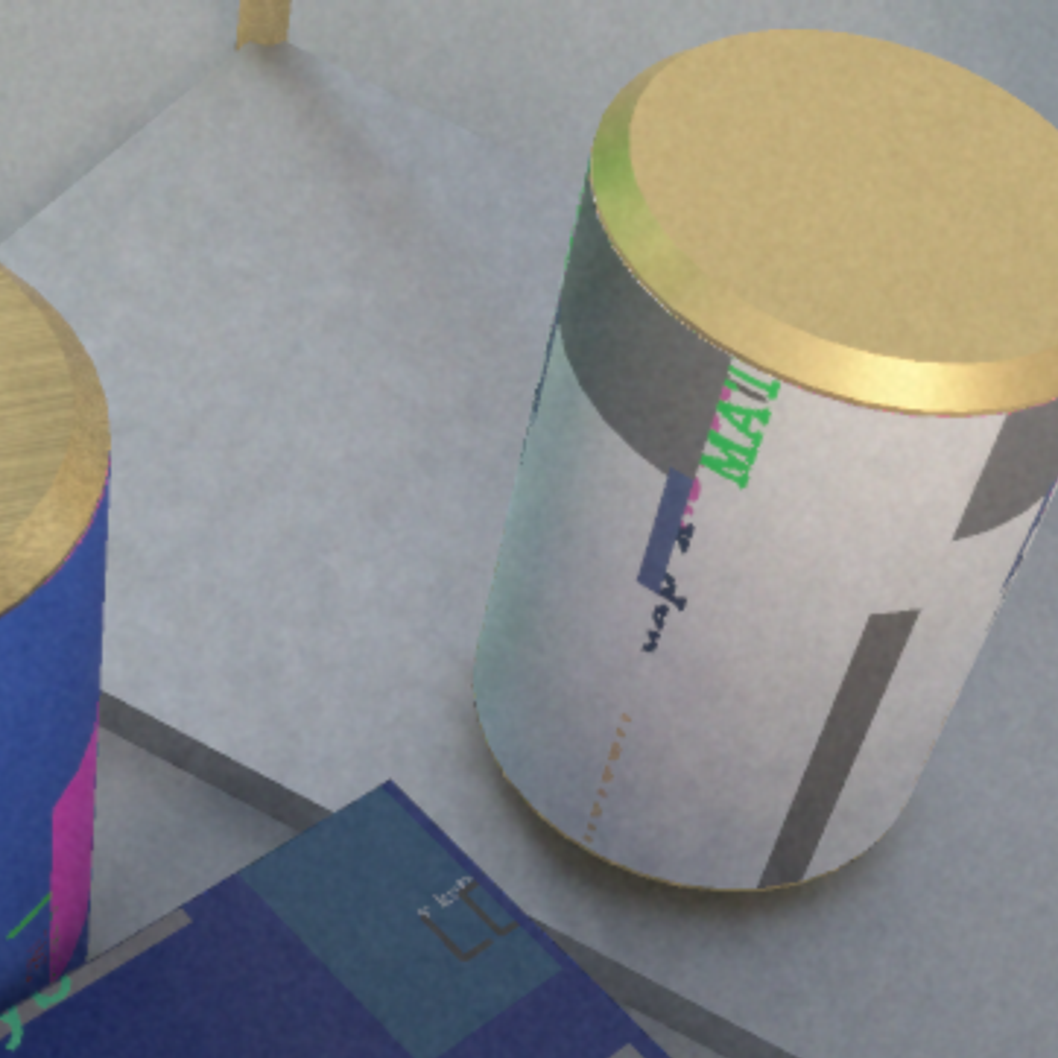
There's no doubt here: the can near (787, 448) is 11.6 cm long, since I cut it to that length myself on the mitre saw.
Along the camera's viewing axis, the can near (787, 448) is 26.8 cm out.
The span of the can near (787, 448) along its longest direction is 11.6 cm.
